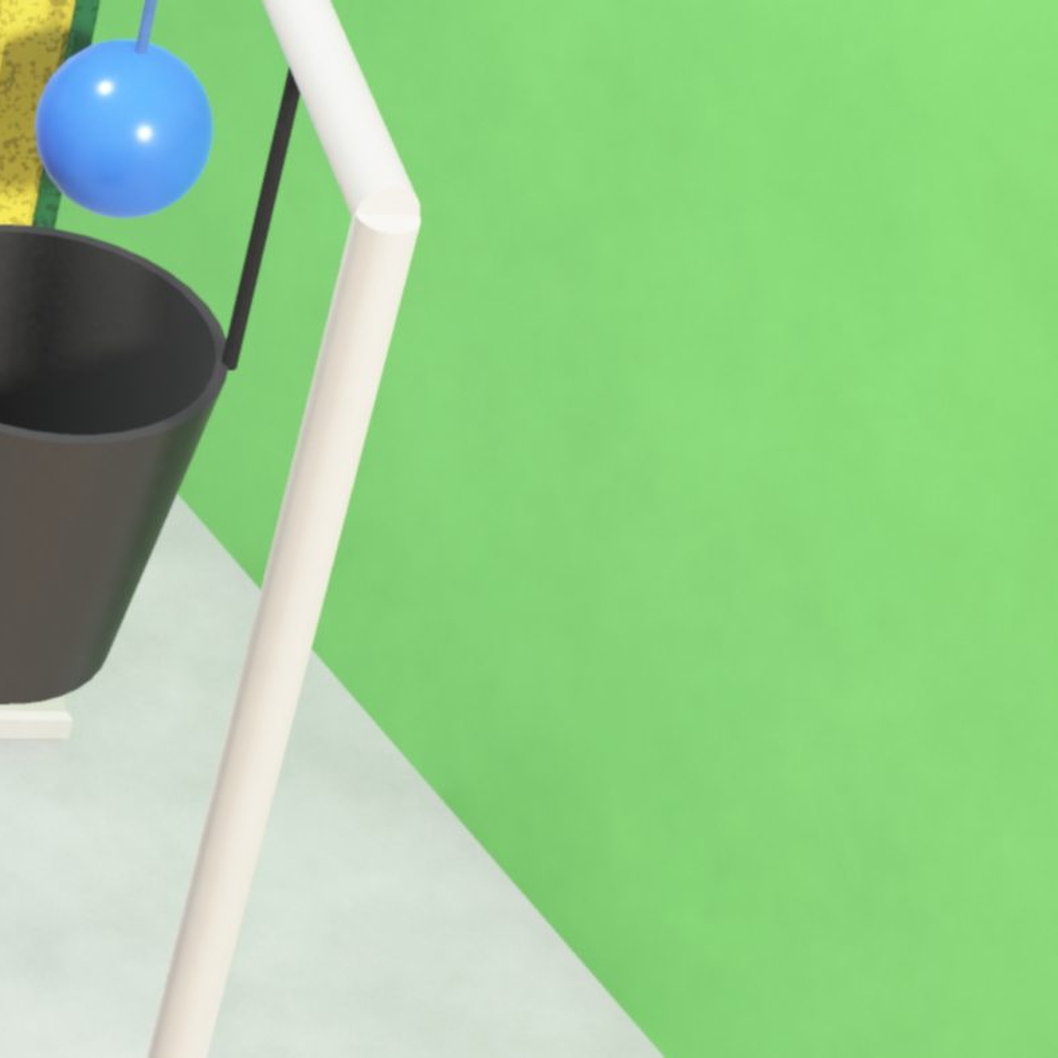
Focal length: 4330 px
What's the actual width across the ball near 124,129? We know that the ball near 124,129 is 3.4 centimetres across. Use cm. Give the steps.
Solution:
Actual size = 3.4 cm (given)
Answer: 3.4 cm
